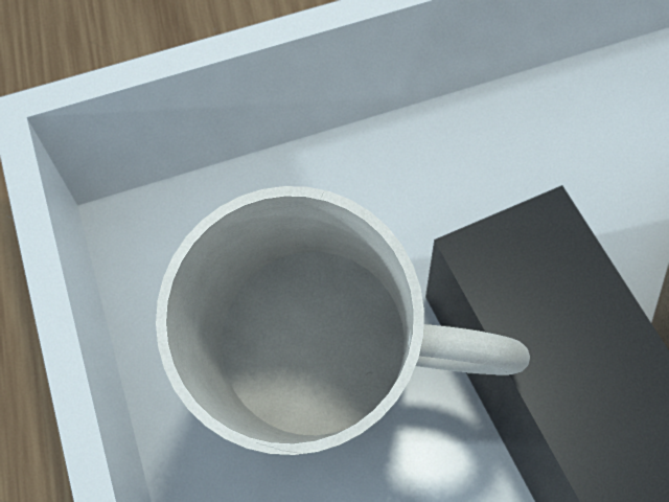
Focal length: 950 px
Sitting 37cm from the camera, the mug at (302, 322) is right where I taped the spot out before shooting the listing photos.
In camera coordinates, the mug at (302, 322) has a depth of 37cm.
